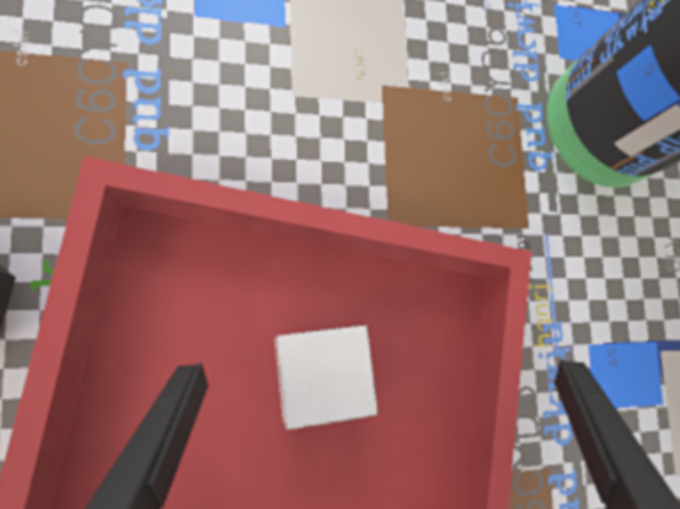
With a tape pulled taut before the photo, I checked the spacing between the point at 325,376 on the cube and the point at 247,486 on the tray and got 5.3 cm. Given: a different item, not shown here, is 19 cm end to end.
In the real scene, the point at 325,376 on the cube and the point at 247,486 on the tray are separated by 5.3 cm, point to point.
